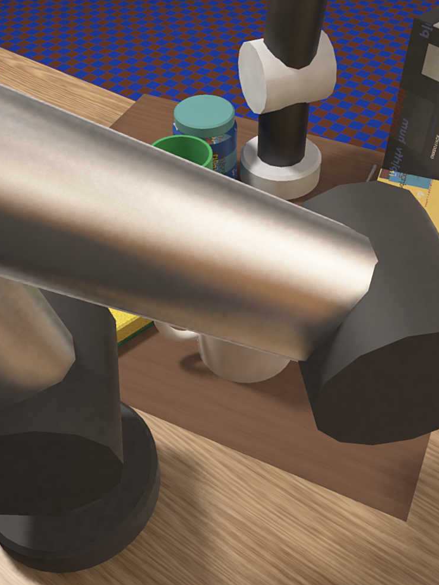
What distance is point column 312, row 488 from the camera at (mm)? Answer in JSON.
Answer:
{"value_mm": 489}
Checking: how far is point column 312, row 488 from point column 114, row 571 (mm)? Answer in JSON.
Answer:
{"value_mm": 159}
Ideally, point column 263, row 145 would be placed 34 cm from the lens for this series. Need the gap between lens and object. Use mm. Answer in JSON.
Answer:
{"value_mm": 698}
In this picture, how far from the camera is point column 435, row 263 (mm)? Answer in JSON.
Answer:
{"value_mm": 318}
